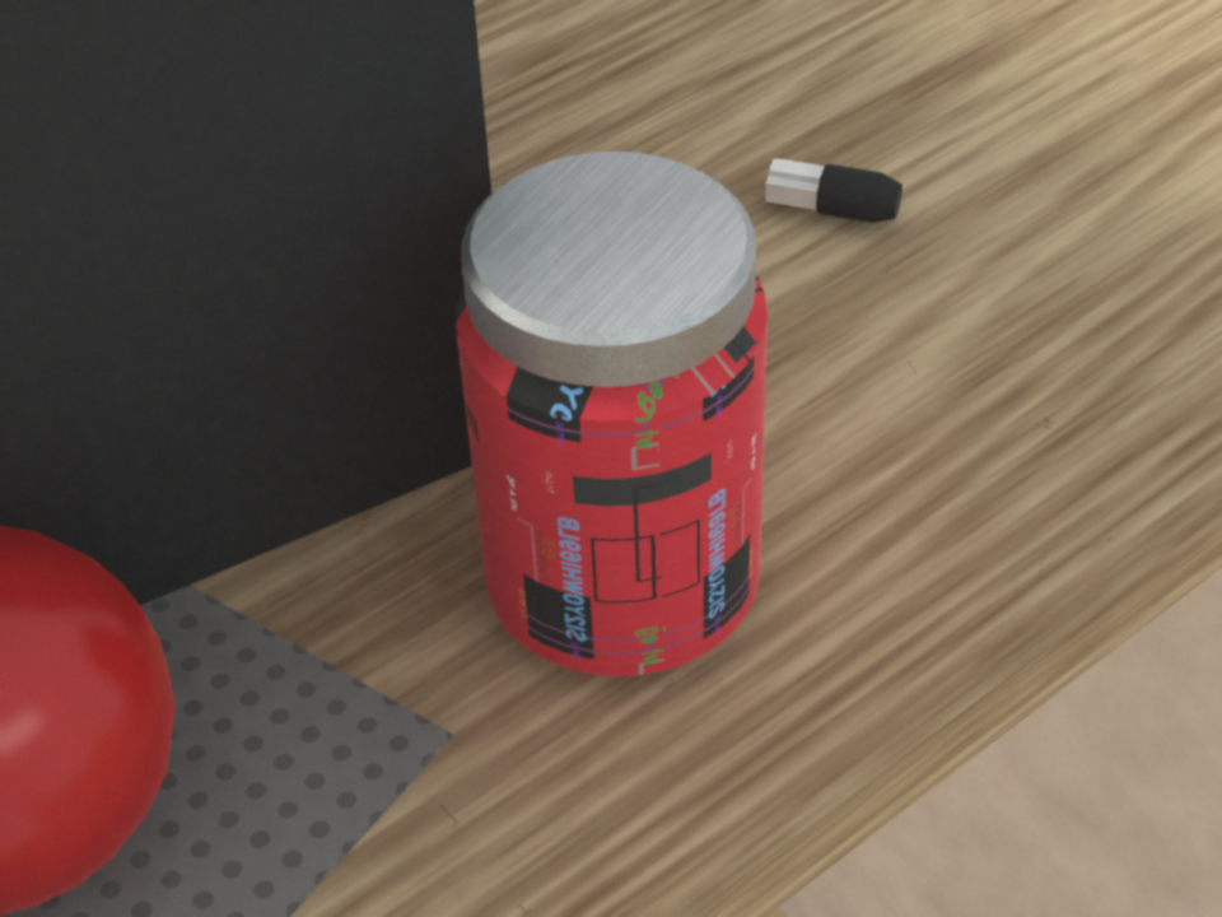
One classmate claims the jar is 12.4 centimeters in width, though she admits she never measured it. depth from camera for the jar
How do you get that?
Actual span ~ 6.3 cm
Opposite edges: (466, 413), (764, 413)
Span in the image = 764 - 466 = 298 px
Focal length ~ 2120 px
Distance = focal length * actual span / span in the image = 2120 * 6.3 / 298 = 44.8 cm
